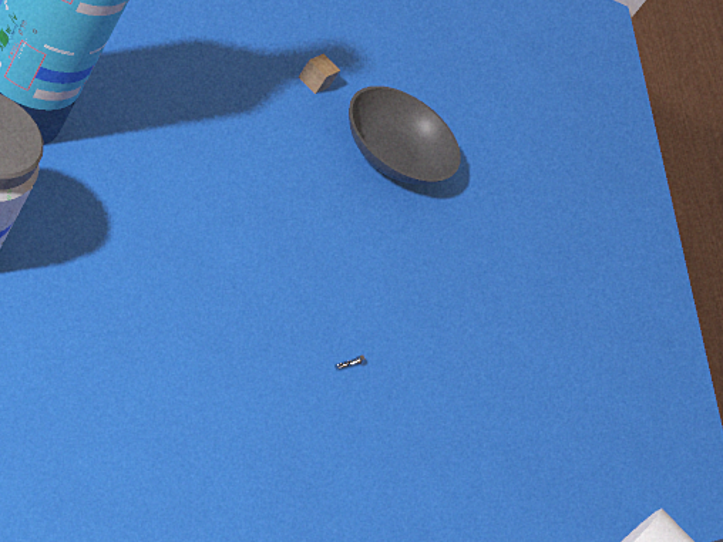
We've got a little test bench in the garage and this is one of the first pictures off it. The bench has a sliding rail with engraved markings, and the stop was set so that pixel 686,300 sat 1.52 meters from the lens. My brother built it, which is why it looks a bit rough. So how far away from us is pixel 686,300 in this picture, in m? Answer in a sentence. I'll go with the given 1.52 meters.
